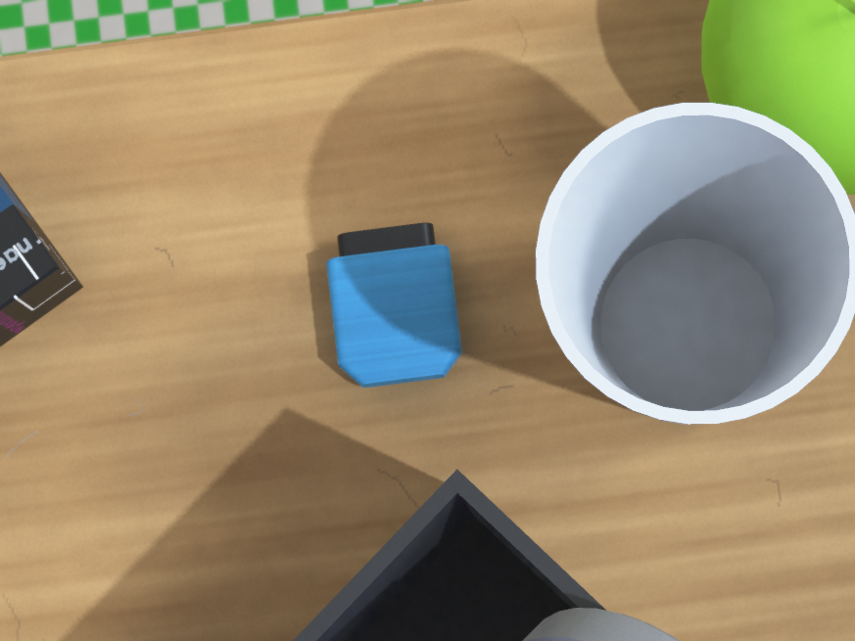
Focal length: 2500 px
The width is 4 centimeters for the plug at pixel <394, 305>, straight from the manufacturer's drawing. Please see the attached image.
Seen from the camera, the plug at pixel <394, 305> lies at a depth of 81 centimeters.
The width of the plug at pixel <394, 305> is 4 centimeters.
